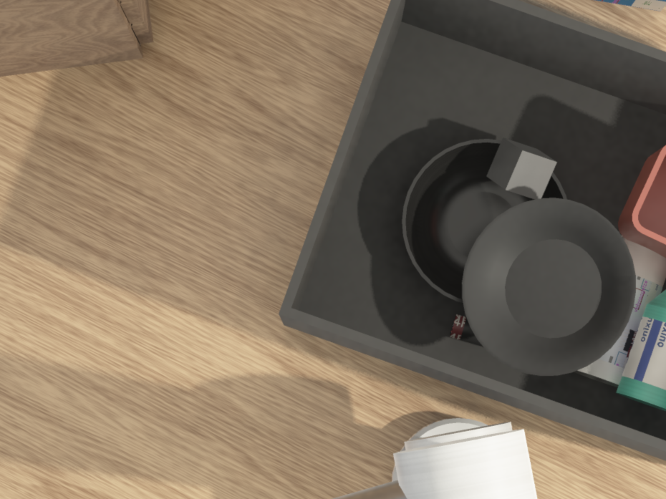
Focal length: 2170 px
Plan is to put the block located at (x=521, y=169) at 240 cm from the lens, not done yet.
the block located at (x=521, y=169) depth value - 186 cm
